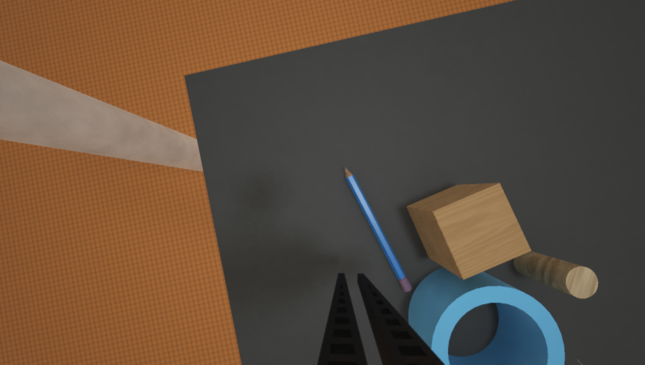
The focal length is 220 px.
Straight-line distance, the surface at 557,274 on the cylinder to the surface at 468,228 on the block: 3.5 in.
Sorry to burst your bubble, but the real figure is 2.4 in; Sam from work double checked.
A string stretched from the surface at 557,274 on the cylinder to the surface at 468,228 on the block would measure 2.4 in.
